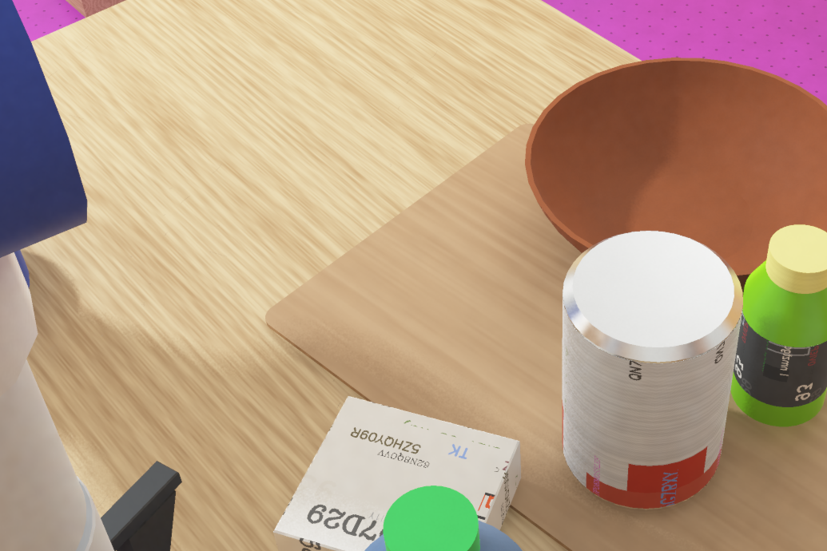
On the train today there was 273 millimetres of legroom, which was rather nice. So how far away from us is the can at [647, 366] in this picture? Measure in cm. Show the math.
Real size ≈ 7.1 cm
Edges: (563, 369), (733, 370)
Size in the image = √((733 - 563)² + (370 - 369)²) = 170 px
Focal length ≈ 1270 px
Depth = focal length · real size / size in the image = 1270 · 7.1 / 170 = 53.0 cm
